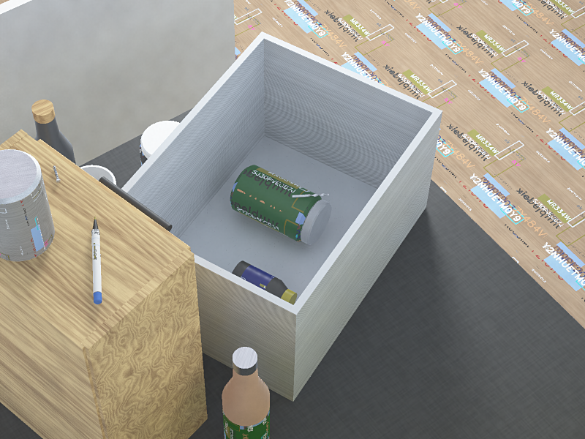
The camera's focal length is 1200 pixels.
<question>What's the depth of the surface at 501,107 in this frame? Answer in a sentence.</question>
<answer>That's 3.06 meters.</answer>
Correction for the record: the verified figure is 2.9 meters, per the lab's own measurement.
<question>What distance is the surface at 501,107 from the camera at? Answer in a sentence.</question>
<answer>It's 2.9 meters, as stated.</answer>
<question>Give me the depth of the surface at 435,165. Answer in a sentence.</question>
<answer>It's 2.79 meters away.</answer>
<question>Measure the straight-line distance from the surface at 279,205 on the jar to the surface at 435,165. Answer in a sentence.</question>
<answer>It comes to 1.16 meters.</answer>
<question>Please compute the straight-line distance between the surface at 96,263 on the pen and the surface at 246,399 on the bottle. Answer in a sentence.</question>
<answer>It comes to 0.27 meters.</answer>
